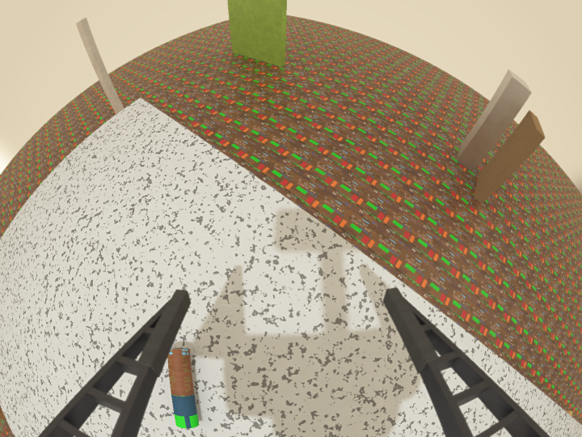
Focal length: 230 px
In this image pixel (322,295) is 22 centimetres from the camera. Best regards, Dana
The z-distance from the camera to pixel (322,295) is 22 centimetres.
